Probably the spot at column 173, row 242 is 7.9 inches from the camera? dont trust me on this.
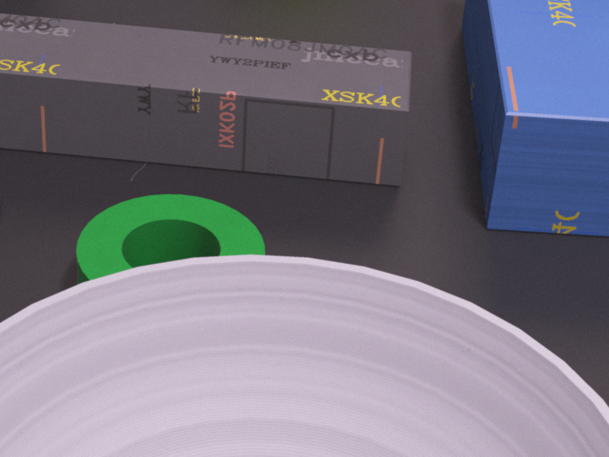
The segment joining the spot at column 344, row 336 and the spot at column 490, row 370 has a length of 1.7 inches.
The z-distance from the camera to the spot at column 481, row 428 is 16.4 inches.
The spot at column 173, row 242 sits 20.1 inches from the camera.
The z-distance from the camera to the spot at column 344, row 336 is 17.1 inches.
